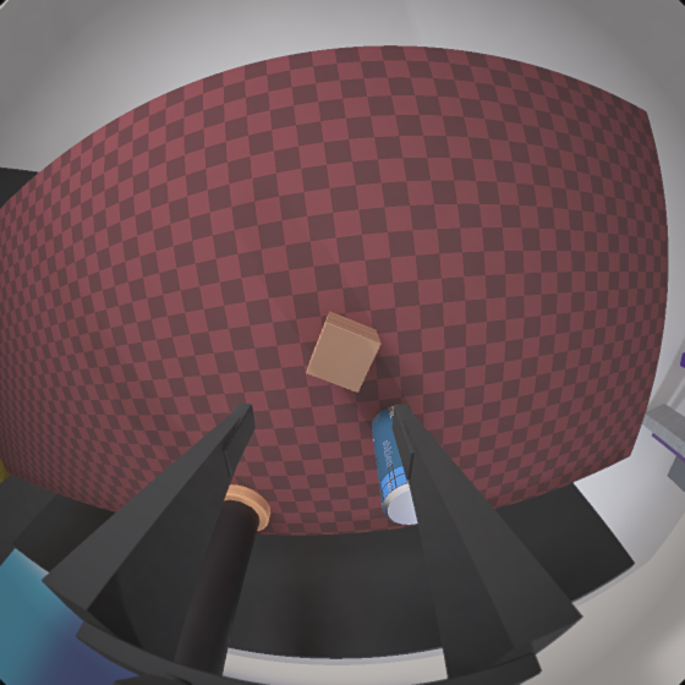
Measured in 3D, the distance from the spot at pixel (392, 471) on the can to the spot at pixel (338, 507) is 20.4 centimetres.
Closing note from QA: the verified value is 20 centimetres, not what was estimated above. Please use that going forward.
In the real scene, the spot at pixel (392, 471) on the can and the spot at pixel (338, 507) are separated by 20 centimetres, point to point.
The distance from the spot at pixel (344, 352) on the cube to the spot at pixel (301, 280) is 8.8 centimetres.
